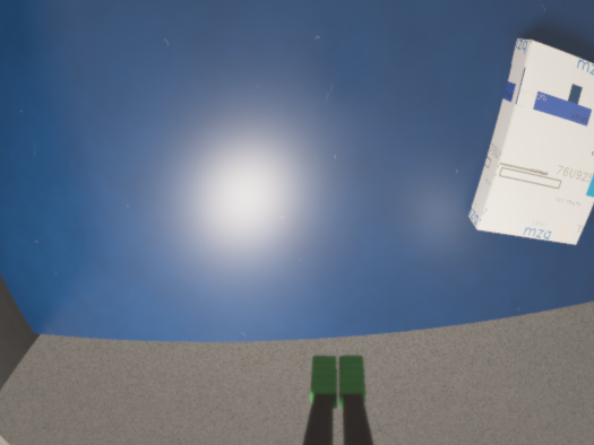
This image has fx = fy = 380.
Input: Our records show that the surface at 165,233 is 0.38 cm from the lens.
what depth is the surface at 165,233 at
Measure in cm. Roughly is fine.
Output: It looks closer to 43 cm, so I'd double-check that 0.38 cm.
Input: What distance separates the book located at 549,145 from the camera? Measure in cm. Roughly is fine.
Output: ~30 cm
